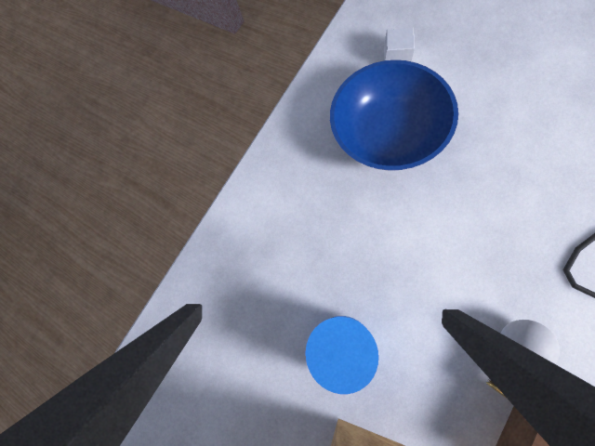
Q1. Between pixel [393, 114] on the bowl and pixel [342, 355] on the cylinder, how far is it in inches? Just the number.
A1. 6.7

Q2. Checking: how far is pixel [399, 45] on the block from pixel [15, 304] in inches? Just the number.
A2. 65.4

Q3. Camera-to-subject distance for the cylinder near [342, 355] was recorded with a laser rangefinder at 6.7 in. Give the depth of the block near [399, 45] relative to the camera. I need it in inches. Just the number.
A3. 9.5

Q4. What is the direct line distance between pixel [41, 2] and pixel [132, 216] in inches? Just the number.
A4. 55.3

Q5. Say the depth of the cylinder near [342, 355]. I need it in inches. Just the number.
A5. 6.7

